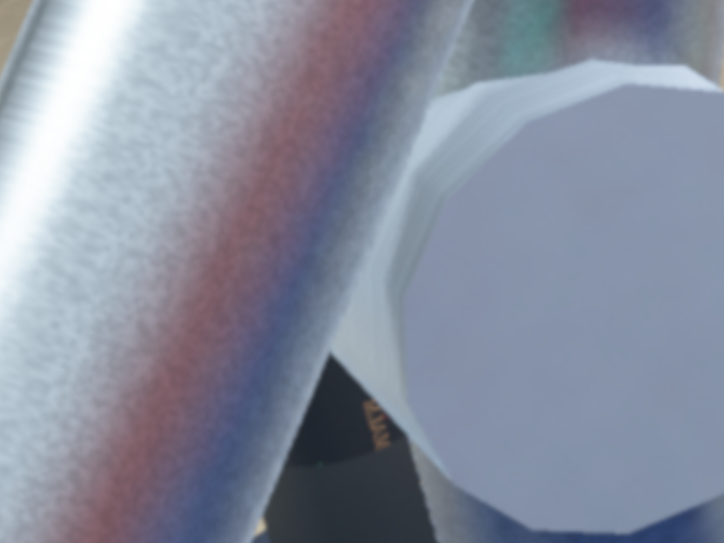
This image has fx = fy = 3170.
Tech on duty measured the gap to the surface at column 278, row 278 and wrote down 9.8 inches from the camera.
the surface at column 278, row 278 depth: 9.8 inches
